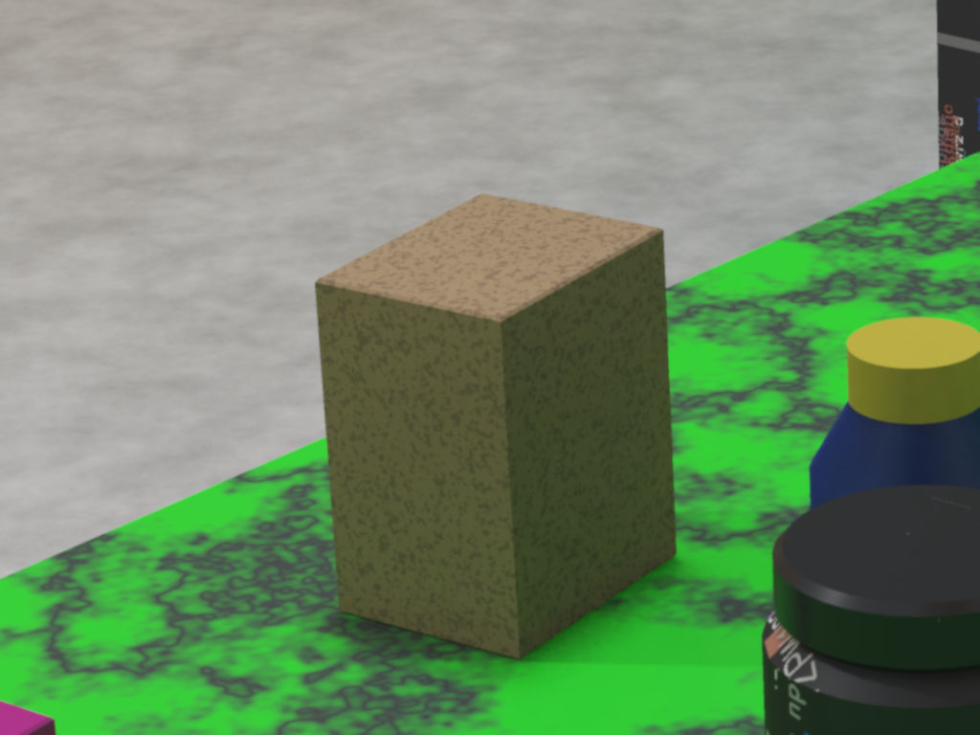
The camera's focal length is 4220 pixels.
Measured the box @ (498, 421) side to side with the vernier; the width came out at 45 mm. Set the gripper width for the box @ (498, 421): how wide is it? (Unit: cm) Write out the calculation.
Actual span = 4.5 cm (as stated)
There's nothing to calculate: the width is 4.5 cm.
